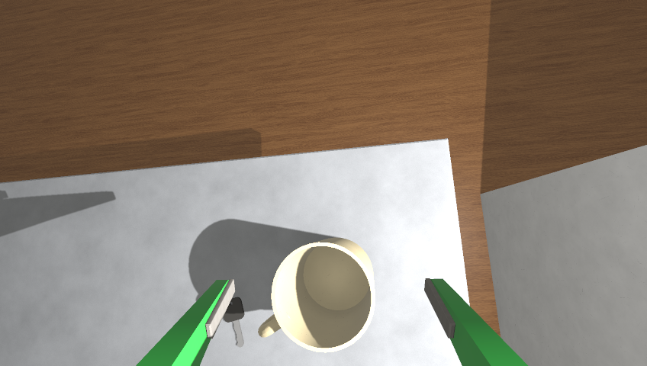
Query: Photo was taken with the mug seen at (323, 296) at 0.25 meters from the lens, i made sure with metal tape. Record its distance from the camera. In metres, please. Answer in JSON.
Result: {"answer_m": 0.25}
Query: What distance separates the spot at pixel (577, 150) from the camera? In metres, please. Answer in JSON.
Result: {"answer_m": 0.89}
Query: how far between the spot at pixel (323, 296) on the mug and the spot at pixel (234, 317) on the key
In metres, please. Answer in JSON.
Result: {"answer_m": 0.08}
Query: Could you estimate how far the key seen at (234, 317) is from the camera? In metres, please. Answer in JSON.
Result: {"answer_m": 0.26}
